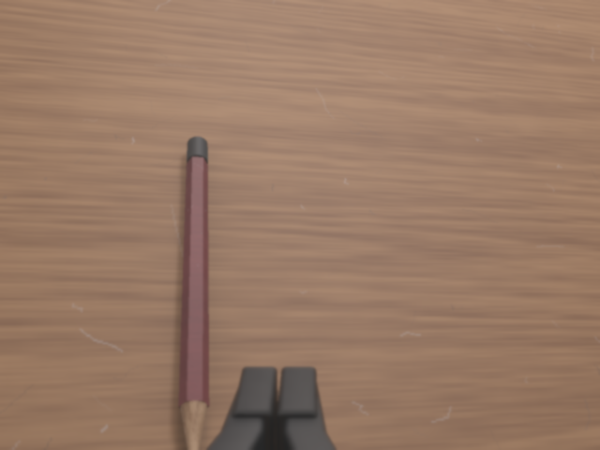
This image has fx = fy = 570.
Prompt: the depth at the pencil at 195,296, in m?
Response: 0.201m

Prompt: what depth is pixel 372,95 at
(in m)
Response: 0.331m

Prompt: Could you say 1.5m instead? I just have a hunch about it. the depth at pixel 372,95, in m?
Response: 0.331m

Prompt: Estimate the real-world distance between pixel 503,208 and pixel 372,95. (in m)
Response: 0.102m

